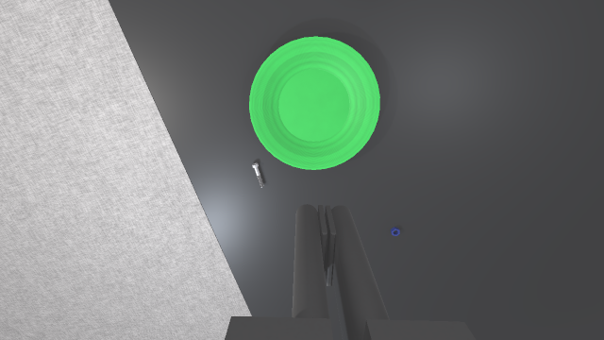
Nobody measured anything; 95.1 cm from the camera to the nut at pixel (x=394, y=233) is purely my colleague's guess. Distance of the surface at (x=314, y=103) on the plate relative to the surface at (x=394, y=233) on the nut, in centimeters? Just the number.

25.8

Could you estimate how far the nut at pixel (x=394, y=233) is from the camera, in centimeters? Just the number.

46.4

